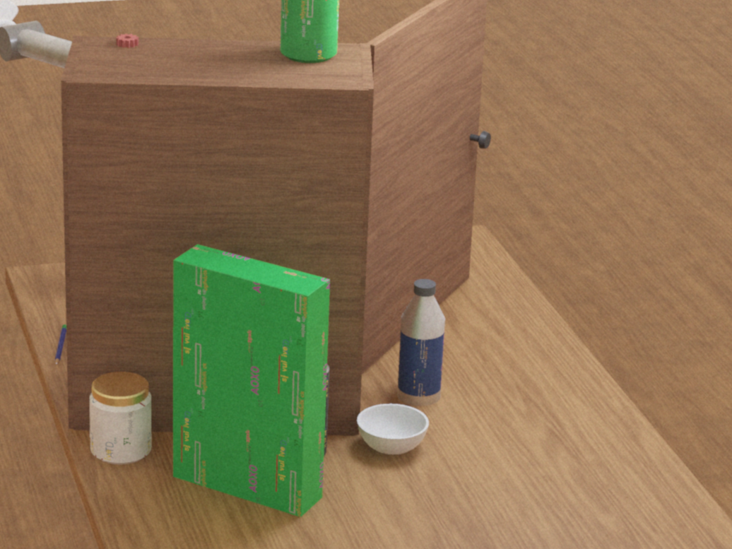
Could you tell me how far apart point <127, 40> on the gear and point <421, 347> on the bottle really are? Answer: Just about 1.9 feet.
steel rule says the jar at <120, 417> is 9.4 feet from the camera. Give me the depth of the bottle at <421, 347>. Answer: The camera is 10 feet from the bottle at <421, 347>.
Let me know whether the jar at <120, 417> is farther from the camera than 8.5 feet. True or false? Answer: true
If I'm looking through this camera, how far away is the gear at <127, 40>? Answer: The depth is 9.5 feet.
